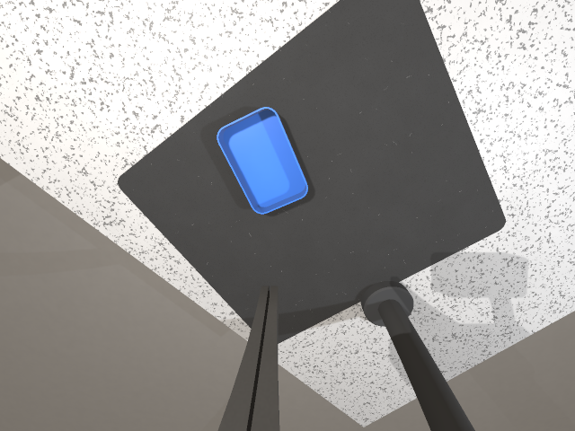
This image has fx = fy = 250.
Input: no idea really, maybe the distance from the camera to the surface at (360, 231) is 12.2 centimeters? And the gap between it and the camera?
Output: I'd estimate 41.4 centimeters.
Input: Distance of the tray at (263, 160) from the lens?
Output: The camera is 37 centimeters from the tray at (263, 160).
